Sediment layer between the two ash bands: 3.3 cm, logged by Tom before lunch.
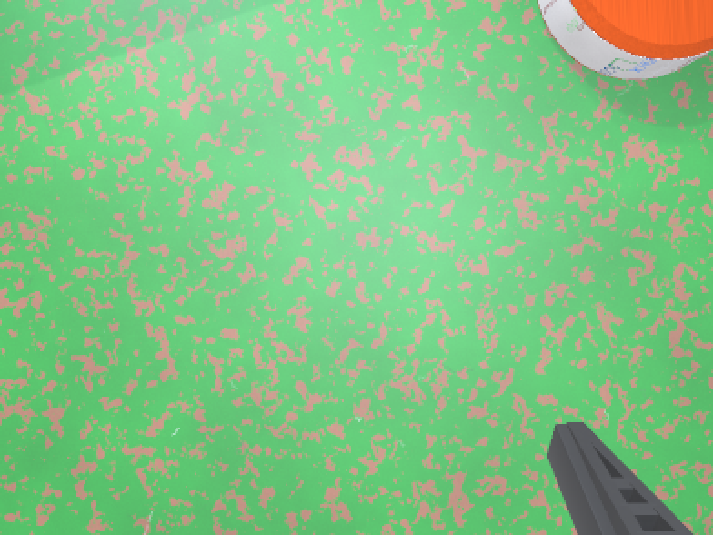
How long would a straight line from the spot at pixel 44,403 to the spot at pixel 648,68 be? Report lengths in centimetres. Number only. 28.8
